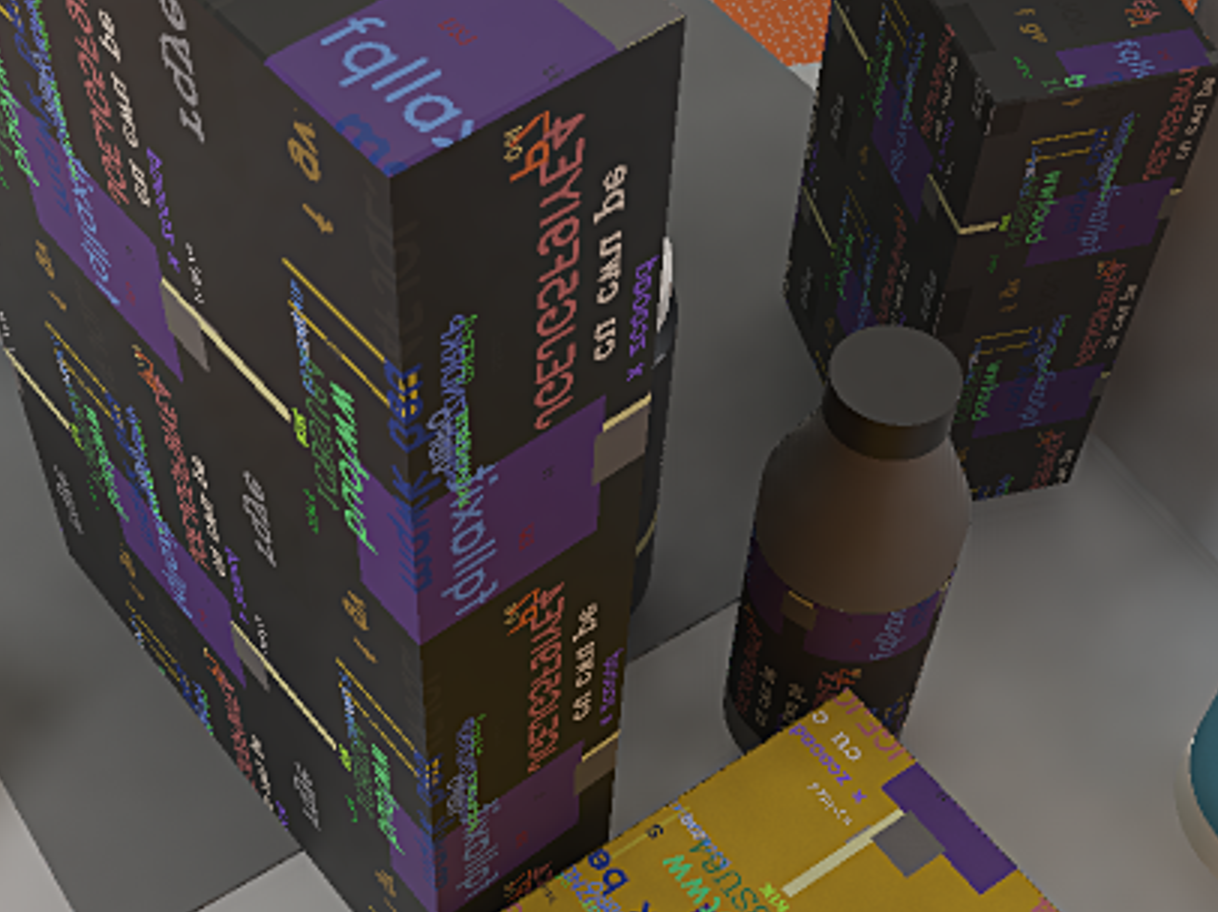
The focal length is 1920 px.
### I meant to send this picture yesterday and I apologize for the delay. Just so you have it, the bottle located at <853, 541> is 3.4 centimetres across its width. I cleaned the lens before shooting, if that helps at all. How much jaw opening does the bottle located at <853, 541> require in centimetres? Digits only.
3.4

